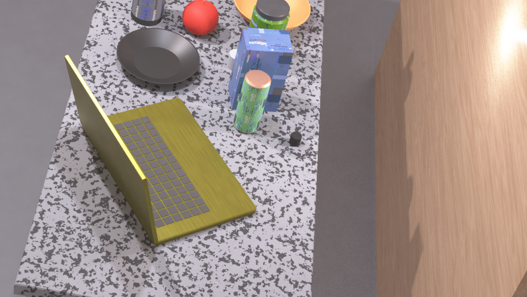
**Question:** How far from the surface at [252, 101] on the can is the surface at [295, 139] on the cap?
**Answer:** Around 0.13 m.

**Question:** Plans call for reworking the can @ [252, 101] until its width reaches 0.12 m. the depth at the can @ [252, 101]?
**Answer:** The depth is 2.24 m.

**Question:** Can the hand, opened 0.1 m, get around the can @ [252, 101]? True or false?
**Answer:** True.

